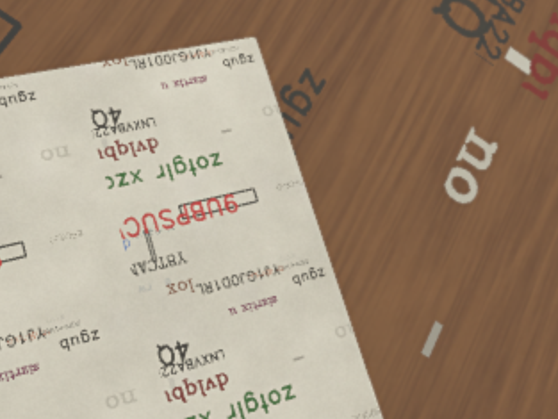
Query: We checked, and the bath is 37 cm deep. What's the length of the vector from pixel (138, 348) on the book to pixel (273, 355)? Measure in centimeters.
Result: 4.8 cm
